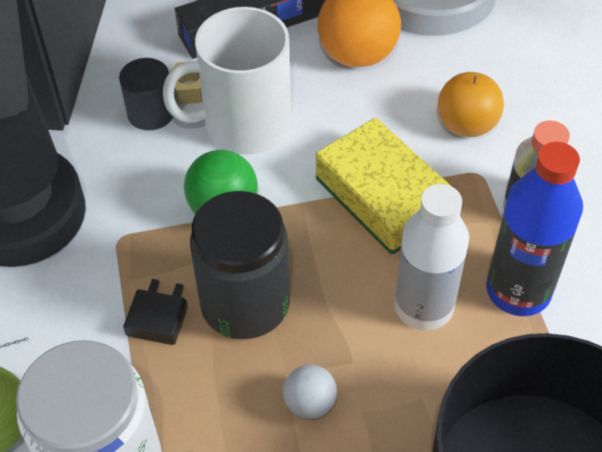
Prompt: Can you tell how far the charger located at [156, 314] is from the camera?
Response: 86.3 cm

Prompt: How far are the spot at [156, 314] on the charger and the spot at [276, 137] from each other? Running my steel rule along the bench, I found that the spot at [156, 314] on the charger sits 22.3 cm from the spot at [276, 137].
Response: 22.3 cm

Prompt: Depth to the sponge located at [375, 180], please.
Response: 91.9 cm

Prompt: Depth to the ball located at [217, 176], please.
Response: 88.9 cm

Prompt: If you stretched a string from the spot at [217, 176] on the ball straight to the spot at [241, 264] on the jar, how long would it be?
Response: 13.7 cm

